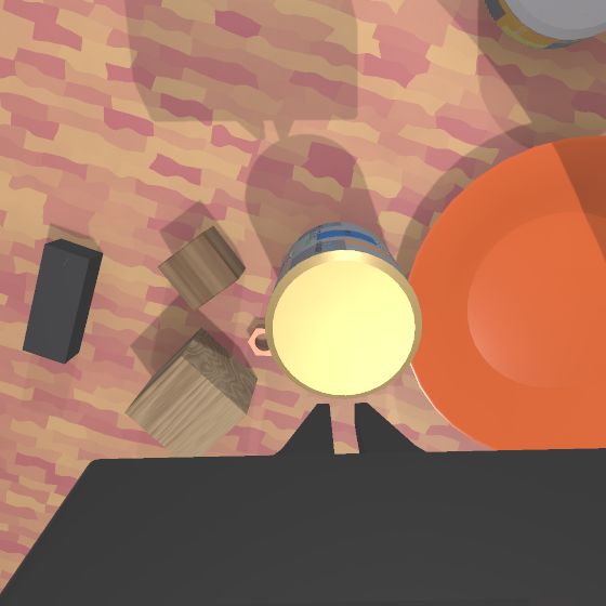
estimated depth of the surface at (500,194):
31.7 cm.
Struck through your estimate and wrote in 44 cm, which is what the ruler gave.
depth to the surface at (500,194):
44 cm.
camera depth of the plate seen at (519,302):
48.1 cm.
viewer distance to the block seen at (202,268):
44.1 cm.
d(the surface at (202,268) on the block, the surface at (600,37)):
37.2 cm.
